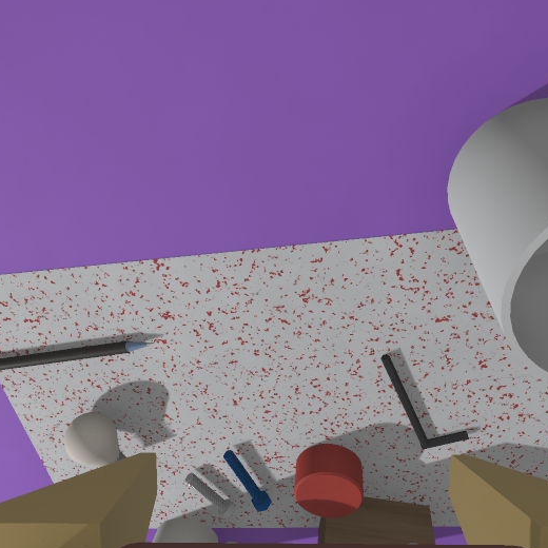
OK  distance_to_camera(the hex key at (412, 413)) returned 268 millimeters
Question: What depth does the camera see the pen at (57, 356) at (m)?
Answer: 0.269

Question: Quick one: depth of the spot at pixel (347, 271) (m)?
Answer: 0.235

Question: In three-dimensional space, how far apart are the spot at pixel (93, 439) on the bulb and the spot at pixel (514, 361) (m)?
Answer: 0.208

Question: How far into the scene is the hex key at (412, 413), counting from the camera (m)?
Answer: 0.268

